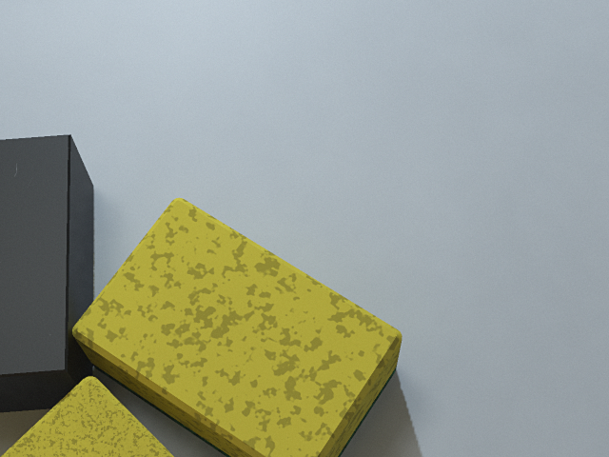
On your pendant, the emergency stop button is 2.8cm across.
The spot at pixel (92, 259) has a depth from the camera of 42cm.
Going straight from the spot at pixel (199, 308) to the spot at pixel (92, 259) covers 7cm.
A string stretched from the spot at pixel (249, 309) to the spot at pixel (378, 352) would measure 5cm.
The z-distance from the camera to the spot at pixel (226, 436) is 35cm.
